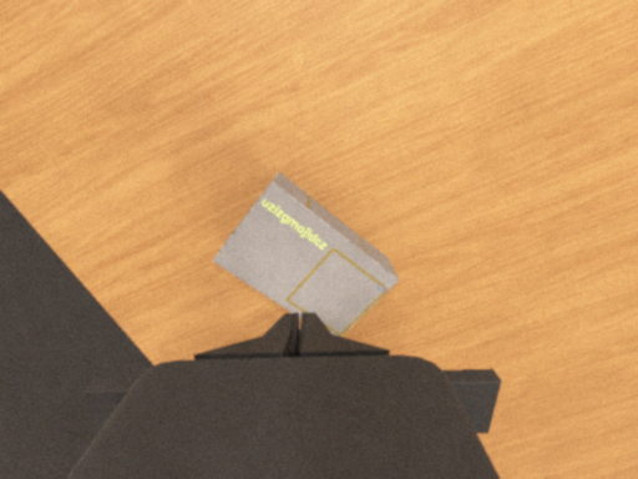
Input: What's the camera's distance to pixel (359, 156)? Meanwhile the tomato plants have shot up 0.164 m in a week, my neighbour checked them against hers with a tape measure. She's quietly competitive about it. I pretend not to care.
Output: approximately 0.213 m
